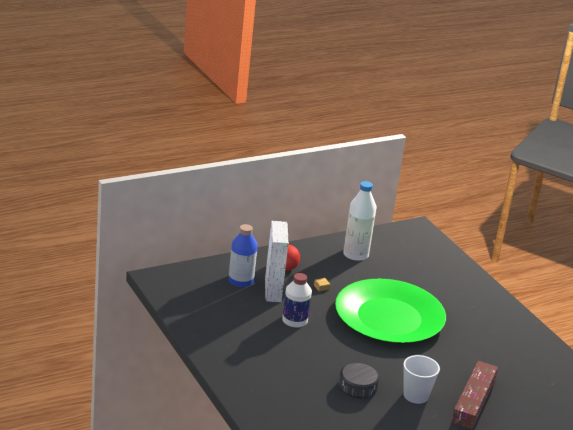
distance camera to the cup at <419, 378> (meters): 2.74
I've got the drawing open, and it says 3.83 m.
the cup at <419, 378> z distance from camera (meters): 3.83
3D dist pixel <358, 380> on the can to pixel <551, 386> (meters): 0.63
